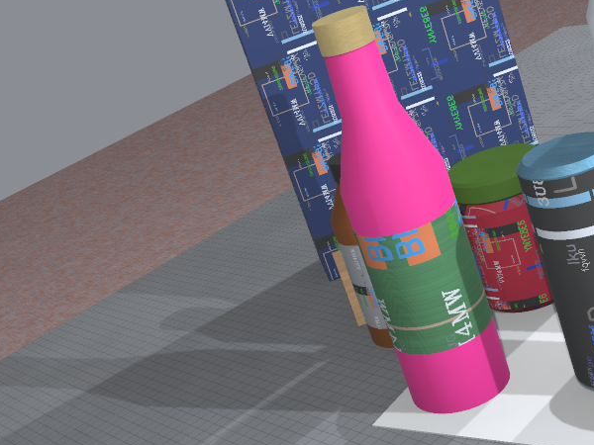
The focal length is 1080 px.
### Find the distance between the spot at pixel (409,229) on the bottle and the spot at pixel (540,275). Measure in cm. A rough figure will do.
14 centimetres

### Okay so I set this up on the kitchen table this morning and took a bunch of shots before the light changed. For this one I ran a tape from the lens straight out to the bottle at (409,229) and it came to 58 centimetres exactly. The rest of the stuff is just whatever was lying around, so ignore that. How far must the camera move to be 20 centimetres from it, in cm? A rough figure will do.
38 centimetres

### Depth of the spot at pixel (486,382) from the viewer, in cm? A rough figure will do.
62 centimetres

